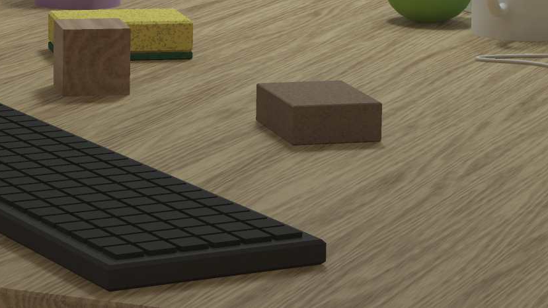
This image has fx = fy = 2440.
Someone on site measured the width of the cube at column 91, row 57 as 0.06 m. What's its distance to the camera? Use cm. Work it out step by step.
Physical size = 6.0 cm (as stated)
Edges: (53, 57), (129, 57)
Size in the image = 129 - 53 = 76 px
Distance = focal length * physical size / size in the image = 2440 * 6.0 / 76 = 192.6 cm
